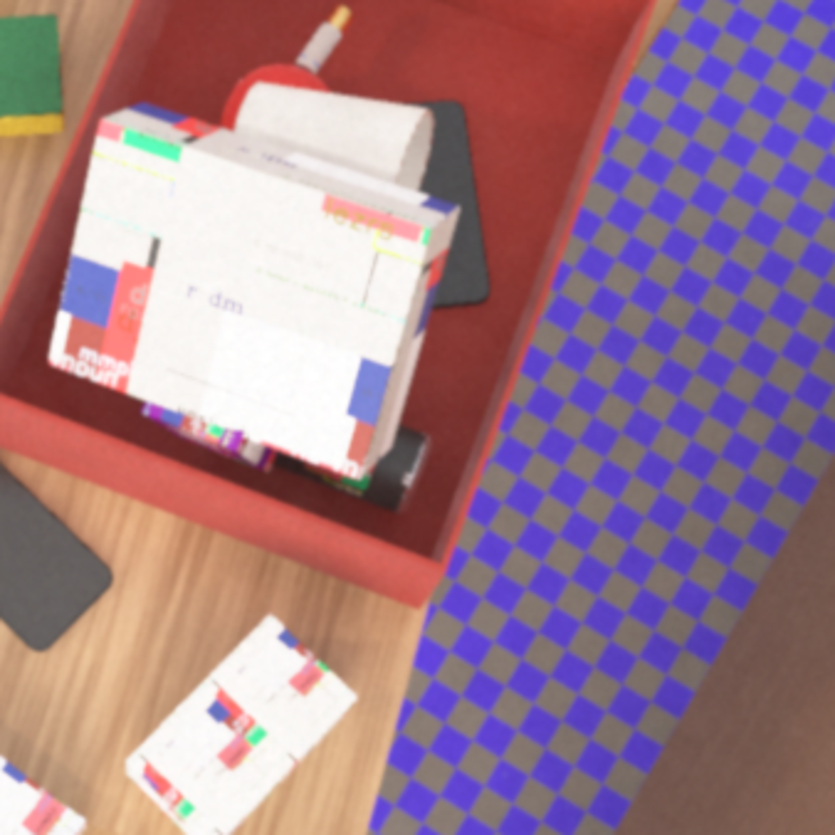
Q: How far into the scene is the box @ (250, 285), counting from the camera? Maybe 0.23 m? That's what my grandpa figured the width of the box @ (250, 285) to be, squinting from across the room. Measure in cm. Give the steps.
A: Physical span ≈ 20.8 cm
Edges: (77, 233), (417, 345)
Span in the image = √((417 - 77)² + (345 - 233)²) = 358 px
Focal length ≈ 2180 px
Distance from the camera = focal length · physical span / span in the image = 2180 · 20.8 / 358 = 126.7 cm
